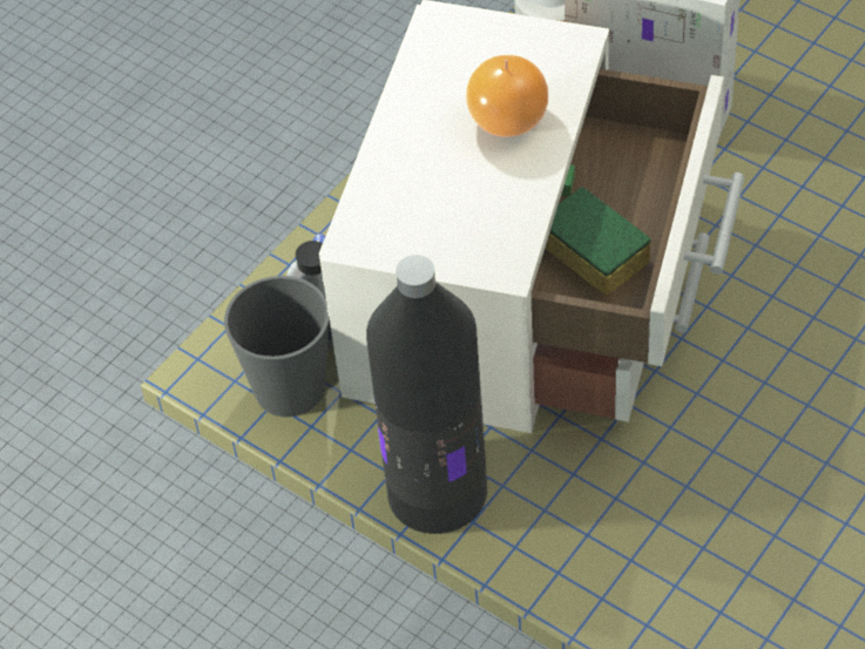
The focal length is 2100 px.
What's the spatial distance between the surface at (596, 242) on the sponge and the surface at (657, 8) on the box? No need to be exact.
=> About 27 centimeters.
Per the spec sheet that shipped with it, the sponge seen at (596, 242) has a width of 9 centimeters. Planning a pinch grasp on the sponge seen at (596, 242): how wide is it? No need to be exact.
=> 9 centimeters.
